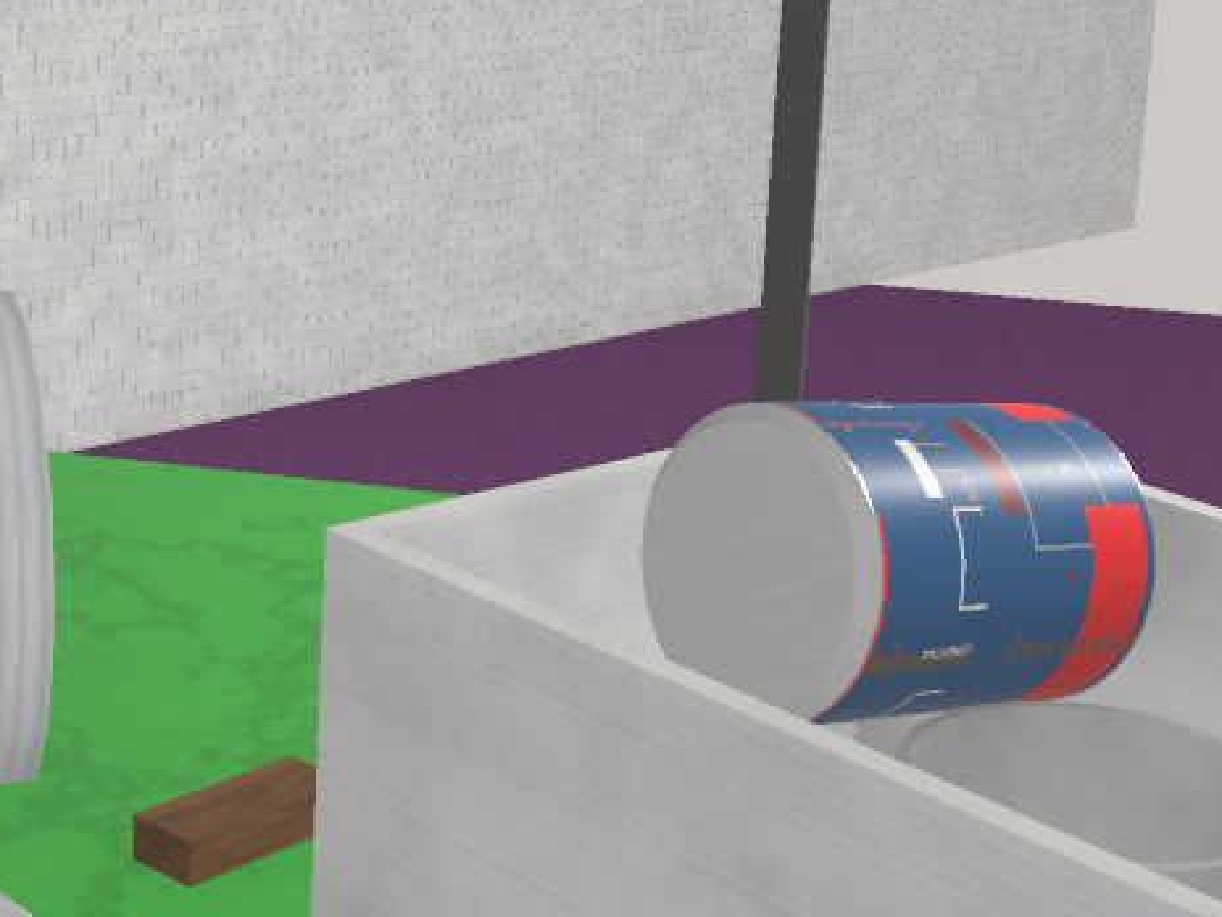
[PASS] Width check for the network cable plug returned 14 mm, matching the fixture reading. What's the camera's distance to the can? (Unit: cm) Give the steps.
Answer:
Physical span ≈ 7.1 cm
Edges: (899, 404), (899, 715)
Span in the image = 715 − 404 = 311 px
Focal length ≈ 2730 px
Depth = focal length × physical span ÷ span in the image = 2730 × 7.1 ÷ 311 = 62.3 cm
